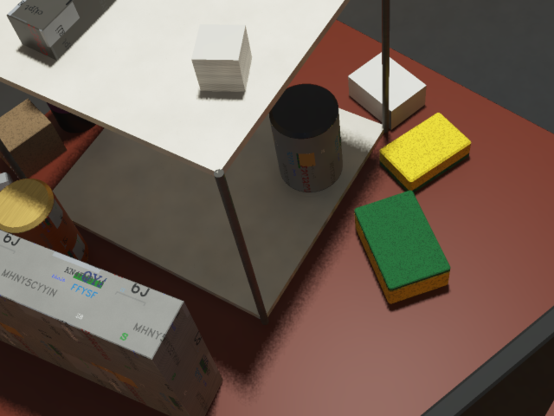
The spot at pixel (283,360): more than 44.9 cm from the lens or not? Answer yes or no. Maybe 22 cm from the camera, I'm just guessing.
yes
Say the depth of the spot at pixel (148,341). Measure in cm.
62.4 cm
